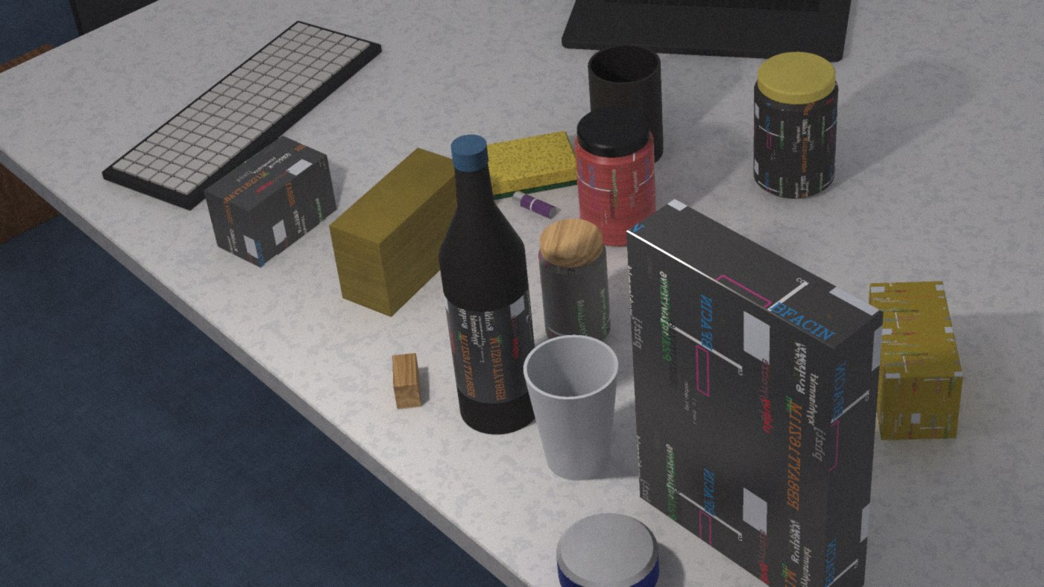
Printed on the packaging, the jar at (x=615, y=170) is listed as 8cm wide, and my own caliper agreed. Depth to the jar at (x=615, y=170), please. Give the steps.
Physical span = 8.0 cm (given)
Edge pixels: (577, 177), (654, 174)
Apparent span = √((654 - 577)² + (177 - 174)²) = 77 px
Focal length ≈ 1750 px
Distance from the camera = focal length · physical span / apparent span = 1750 · 8.0 / 77 = 181.8 cm
